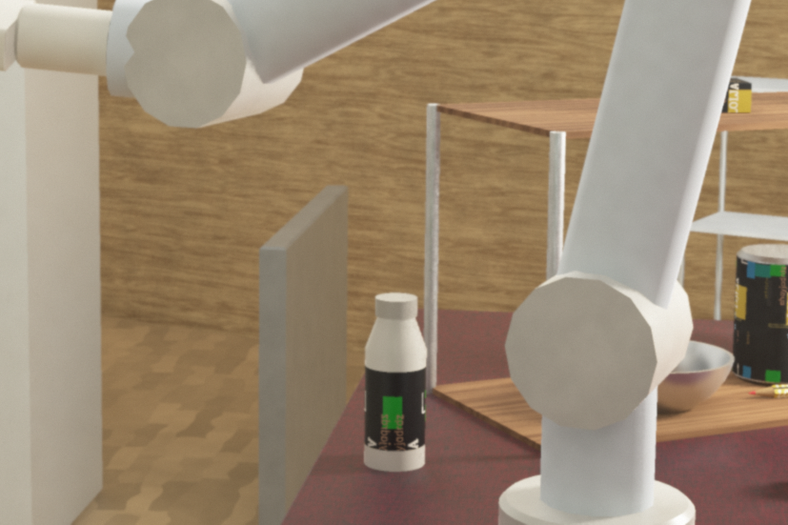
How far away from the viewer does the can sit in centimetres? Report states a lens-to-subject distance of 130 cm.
130 cm
